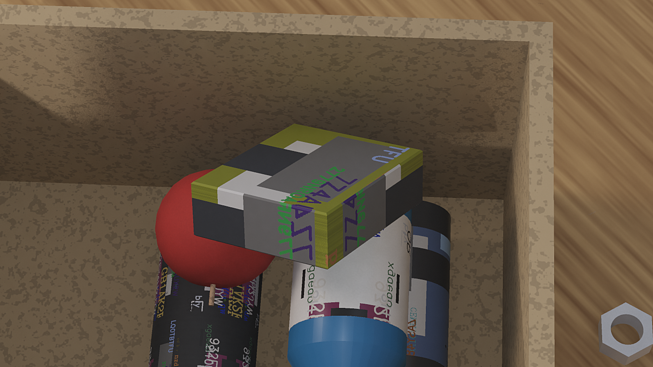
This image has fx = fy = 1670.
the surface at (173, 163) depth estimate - 875 millimetres.
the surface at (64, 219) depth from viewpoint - 895 millimetres.
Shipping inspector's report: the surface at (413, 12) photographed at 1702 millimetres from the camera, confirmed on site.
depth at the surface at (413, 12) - 1702 millimetres.
